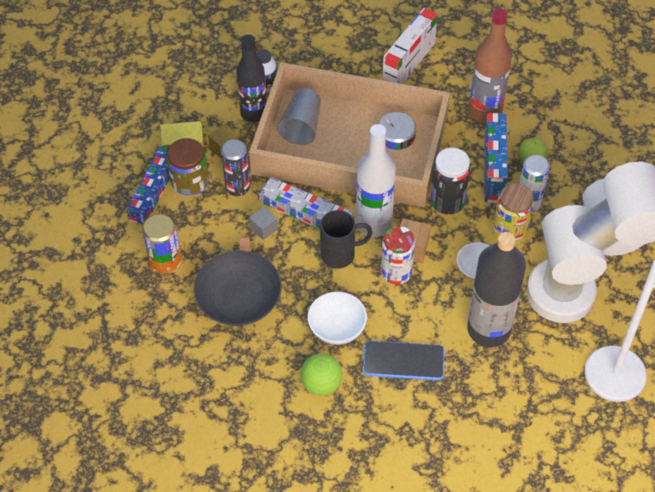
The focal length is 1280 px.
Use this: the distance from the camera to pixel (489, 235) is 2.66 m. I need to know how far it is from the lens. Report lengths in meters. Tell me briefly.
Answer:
It's 2.66 m away.
